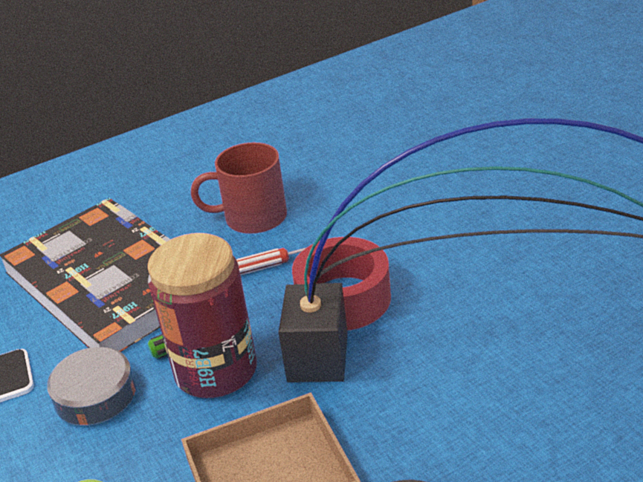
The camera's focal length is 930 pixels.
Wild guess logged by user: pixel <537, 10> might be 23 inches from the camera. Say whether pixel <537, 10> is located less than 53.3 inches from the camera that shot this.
no
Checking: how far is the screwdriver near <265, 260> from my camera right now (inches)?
43.3 inches
